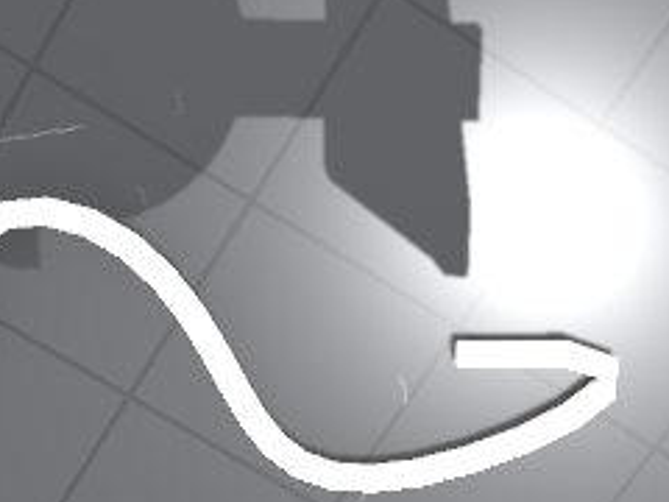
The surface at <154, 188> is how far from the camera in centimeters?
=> 19.3cm.
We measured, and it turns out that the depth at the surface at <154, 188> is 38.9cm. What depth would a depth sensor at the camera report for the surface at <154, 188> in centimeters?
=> 38.9cm.
